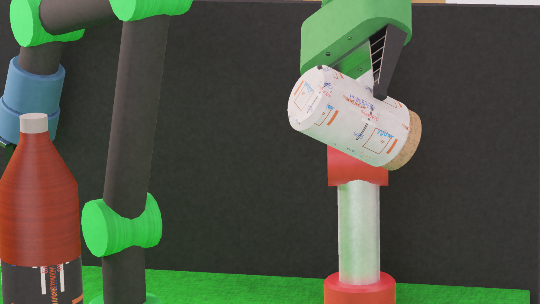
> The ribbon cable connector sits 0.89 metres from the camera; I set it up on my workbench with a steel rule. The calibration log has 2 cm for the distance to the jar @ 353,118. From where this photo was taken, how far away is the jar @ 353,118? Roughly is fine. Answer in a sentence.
That 2 cm doesn't fit this picture. I'd estimate 2 metres.
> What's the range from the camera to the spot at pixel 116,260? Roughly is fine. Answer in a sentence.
I'd estimate 2.4 metres.
